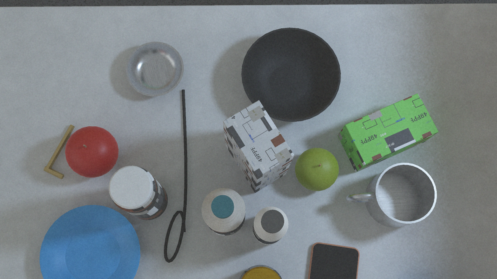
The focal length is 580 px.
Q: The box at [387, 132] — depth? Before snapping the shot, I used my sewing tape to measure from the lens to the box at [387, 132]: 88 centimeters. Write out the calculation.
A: Depth = 88.0 cm, as given
There's nothing to calculate: the depth is 88.0 cm.
